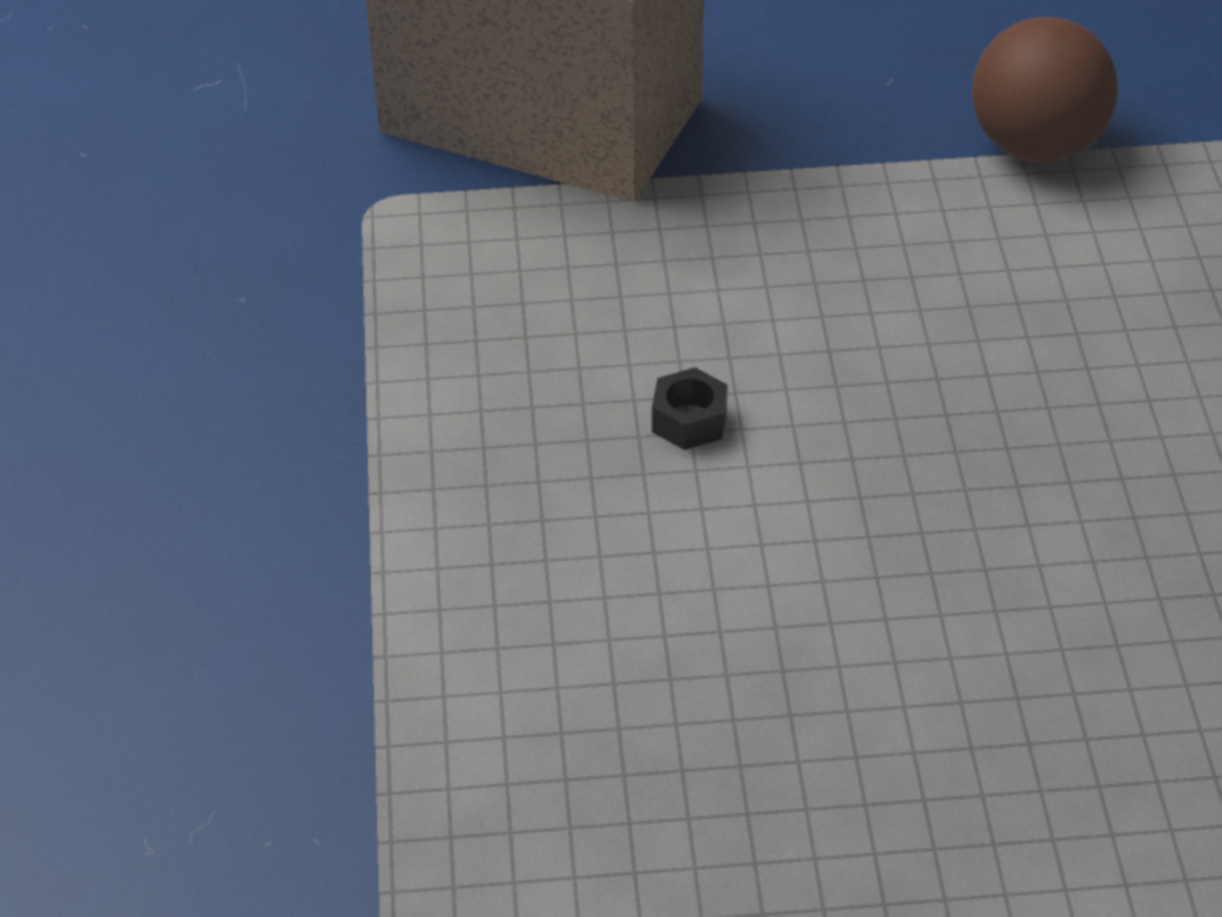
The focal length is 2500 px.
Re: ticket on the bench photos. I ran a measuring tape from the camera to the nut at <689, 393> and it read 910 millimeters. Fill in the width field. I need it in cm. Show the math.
Distance = 91.0 cm (given)
Endpoints: (653, 408), (726, 408)
Span in pixels = 726 - 653 = 73 px
True span = distance * span in pixels / focal length = 91.0 * 73 / 2500 = 2.7 cm
